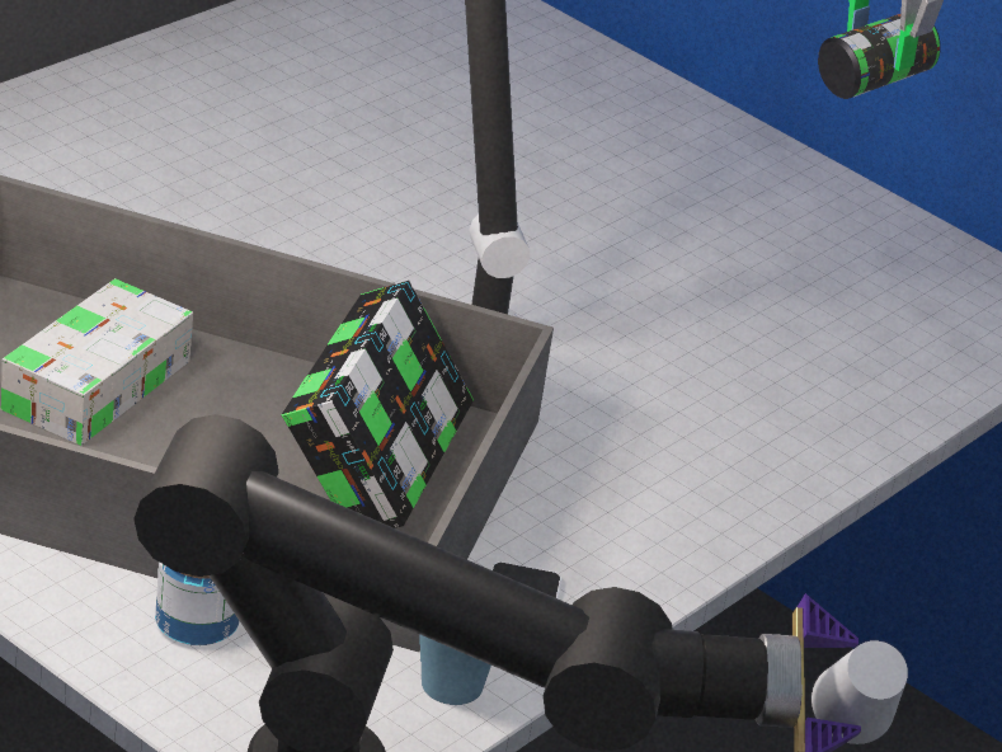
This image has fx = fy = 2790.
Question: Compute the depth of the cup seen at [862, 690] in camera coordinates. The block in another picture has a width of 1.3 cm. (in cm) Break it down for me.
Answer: Actual size ≈ 6.4 cm
Opposite edges: (833, 665), (895, 714)
Size in pixels = sqrt((895 - 833)^2 + (714 - 665)^2) = 79 px
Distance from the camera = focal length * actual size / size in pixels = 2790 * 6.4 / 79 = 226.0 cm
